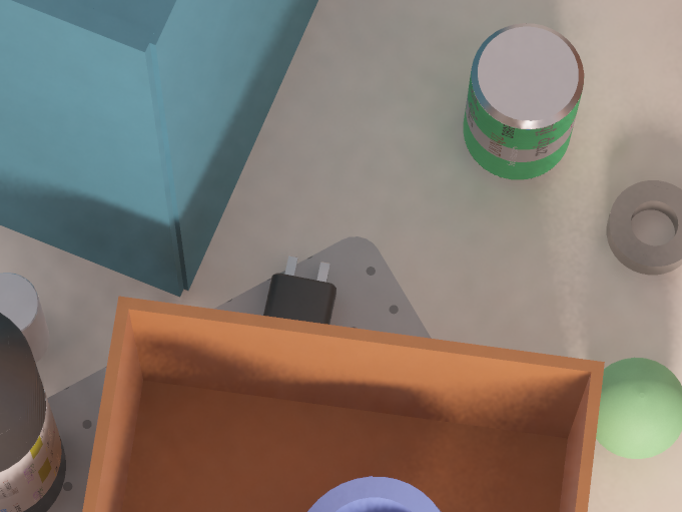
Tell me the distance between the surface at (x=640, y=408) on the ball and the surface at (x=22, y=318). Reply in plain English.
Roughly 40cm.
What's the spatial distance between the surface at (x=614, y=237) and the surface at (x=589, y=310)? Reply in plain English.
About 5cm, straight-line.
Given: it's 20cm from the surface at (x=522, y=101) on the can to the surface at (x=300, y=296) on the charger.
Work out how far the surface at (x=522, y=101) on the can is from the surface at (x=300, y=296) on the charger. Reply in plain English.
That's given as 20cm.
